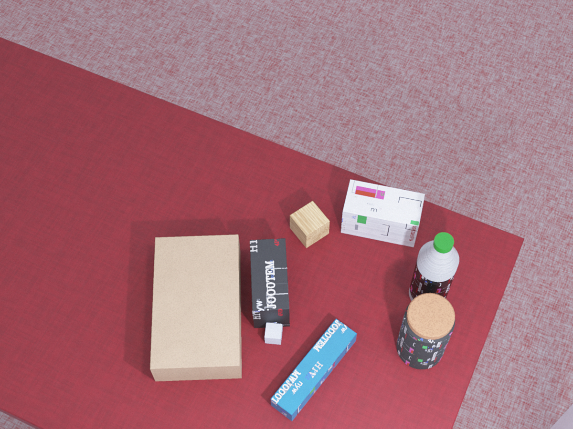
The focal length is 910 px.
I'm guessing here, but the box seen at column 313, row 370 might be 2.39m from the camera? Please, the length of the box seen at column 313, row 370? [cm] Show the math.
Depth ≈ 146.0 cm
Endpoints: (279, 411), (347, 327)
Span in pixels = √((347 - 279)² + (411 - 327)²) = 108 px
Real span = depth · span in pixels / focal length = 146.0 · 108 / 910 = 17.3 cm
